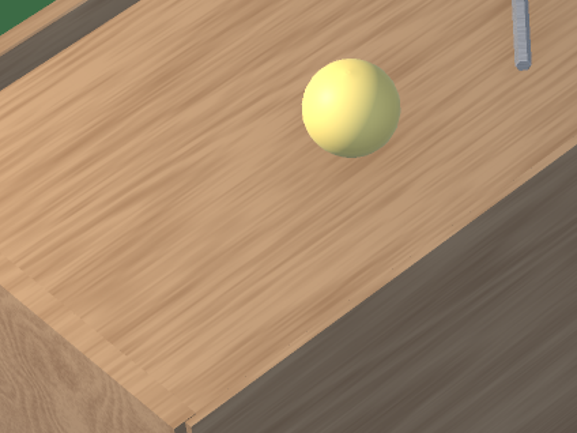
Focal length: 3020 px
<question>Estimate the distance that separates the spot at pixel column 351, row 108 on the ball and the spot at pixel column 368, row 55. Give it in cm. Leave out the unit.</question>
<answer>7.5</answer>
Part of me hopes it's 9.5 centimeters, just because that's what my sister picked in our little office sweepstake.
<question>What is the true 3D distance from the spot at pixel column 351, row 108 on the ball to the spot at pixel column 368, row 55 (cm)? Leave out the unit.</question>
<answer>7.5</answer>
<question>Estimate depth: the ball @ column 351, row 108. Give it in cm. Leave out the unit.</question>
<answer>119.5</answer>
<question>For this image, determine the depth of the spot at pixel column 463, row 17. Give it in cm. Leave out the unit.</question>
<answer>127.6</answer>
